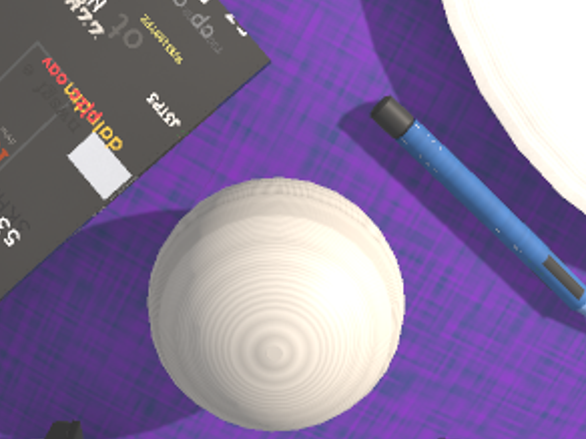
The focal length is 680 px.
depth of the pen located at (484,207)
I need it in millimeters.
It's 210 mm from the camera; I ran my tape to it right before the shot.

210 mm.

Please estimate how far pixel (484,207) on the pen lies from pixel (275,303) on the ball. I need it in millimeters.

88 mm.

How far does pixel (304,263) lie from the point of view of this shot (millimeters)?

157 mm.

